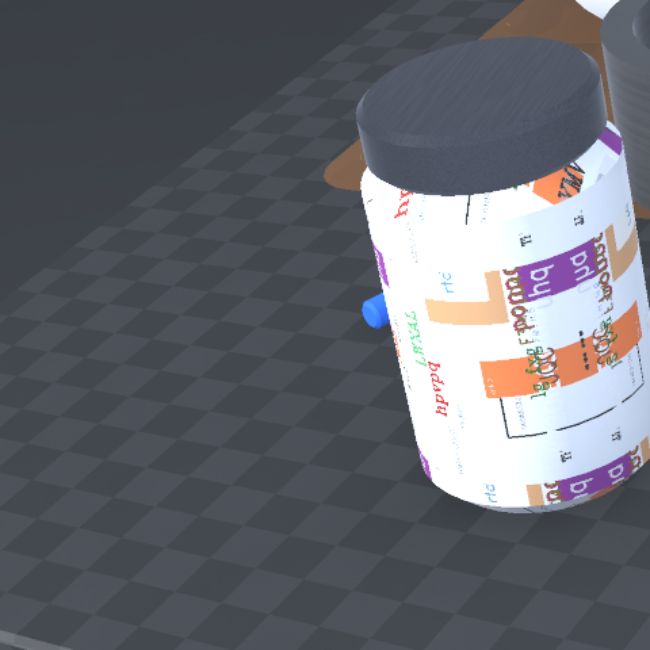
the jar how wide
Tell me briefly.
I'd say 6 cm.
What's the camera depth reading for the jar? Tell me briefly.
Looks like 50.9 cm.
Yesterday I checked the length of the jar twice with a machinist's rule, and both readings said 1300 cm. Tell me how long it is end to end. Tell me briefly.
That 1300 cm doesn't fit this picture. I'd estimate 11.3 cm.
